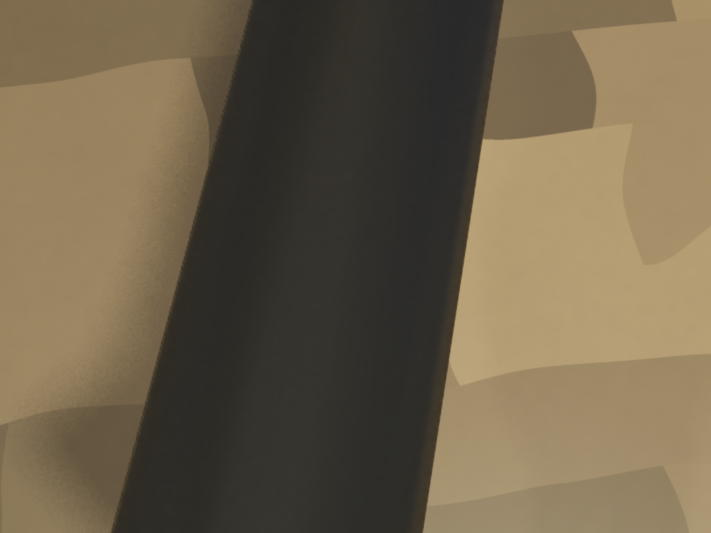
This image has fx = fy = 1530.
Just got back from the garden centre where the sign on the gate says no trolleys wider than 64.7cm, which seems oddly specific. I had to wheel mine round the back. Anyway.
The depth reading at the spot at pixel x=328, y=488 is 18.4cm.
